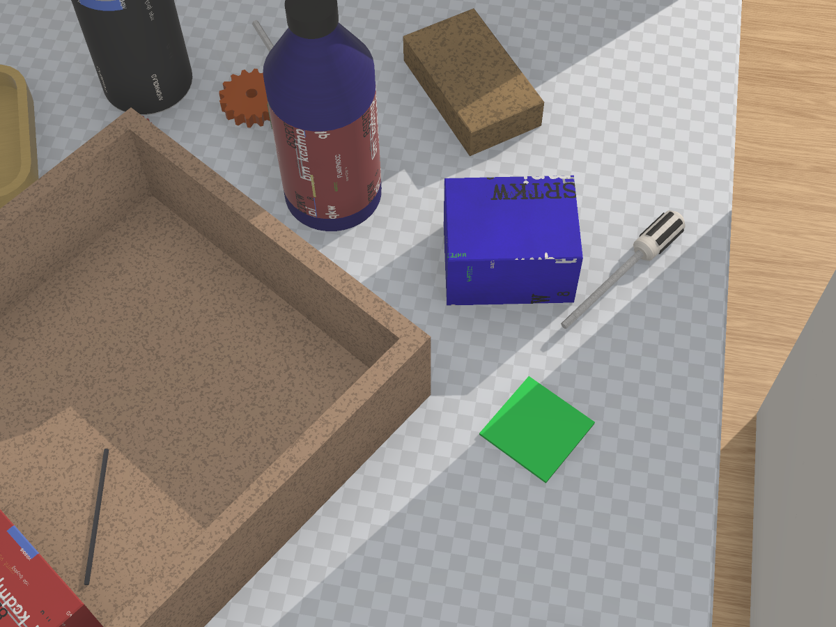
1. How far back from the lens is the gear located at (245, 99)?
86.1 centimetres.
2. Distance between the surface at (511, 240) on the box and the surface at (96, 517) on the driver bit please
Straight line: 30.3 centimetres.
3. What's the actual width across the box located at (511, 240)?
The box located at (511, 240): about 8.5 centimetres.
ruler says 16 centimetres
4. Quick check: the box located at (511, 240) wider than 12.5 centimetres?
Yes.
